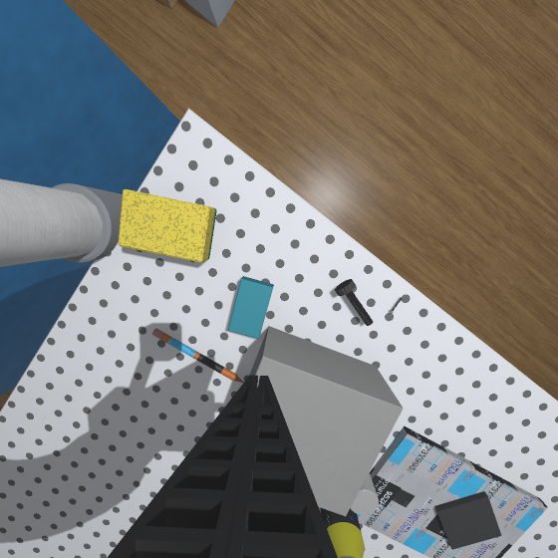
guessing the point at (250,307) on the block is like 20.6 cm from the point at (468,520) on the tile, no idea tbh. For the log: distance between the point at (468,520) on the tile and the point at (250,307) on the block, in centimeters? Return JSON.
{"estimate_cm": 41.7}
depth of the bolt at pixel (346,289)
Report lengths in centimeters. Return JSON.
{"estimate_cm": 30.2}
